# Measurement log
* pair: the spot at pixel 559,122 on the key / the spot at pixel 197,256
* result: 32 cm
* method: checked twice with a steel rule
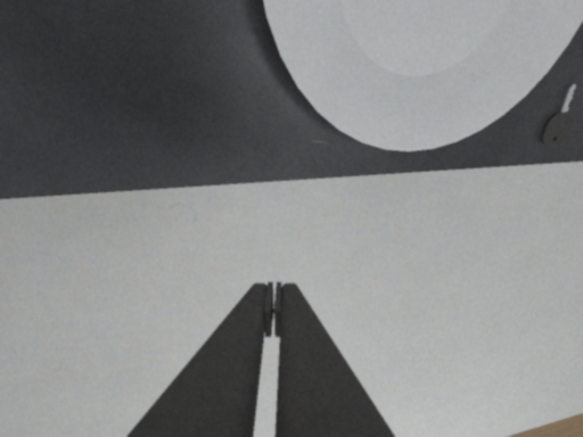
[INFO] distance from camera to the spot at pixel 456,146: 25 cm.
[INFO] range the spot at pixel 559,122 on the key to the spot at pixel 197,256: 32 cm.
